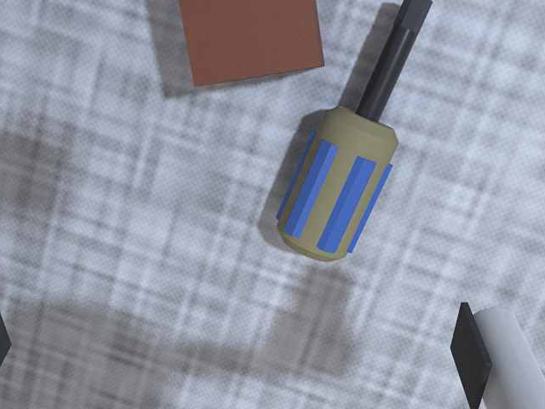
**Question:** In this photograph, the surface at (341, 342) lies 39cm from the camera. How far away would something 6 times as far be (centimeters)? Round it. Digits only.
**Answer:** 234

